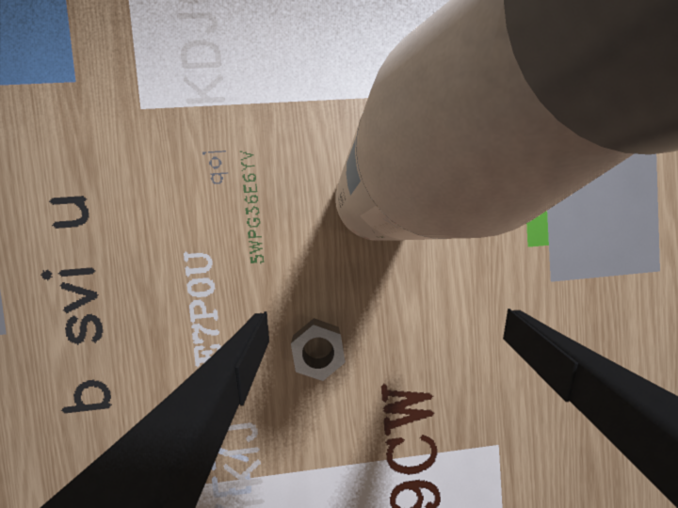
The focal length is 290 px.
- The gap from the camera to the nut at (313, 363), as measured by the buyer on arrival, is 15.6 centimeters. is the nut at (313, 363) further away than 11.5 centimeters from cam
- yes
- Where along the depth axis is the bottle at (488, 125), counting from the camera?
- 3.7 centimeters
